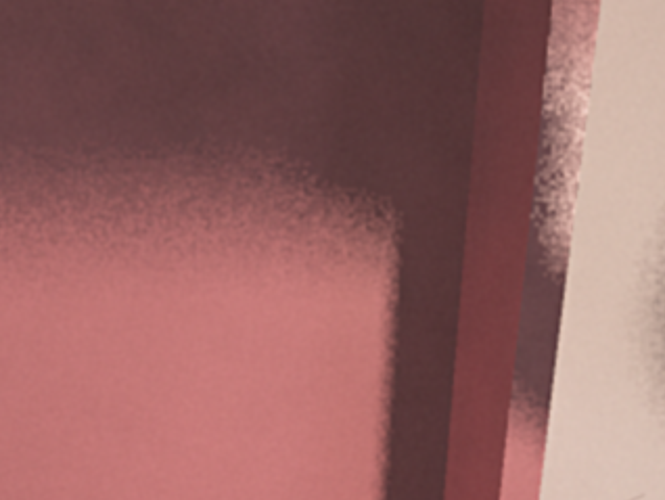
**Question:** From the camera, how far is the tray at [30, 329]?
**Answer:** approximately 18.2 centimetres

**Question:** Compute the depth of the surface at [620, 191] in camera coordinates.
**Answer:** approximately 18.6 centimetres

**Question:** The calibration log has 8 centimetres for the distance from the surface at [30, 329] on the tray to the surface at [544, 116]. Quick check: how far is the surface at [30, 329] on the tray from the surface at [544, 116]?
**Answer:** 8 centimetres

